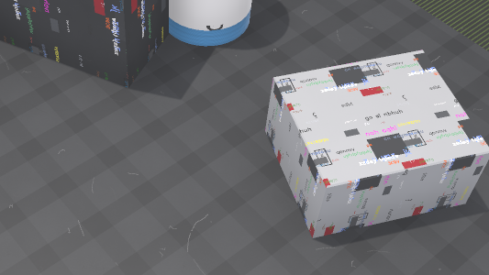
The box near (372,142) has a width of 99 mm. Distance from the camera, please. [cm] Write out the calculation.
Physical span = 9.9 cm (your figure)
Edges: (278, 161), (468, 118)
Apparent span = √((468 − 278)² + (161 − 118)²) = 195 px
Focal length ≈ 750 px
Depth = focal length × physical span ÷ apparent span = 750 × 9.9 ÷ 195 = 38.1 cm
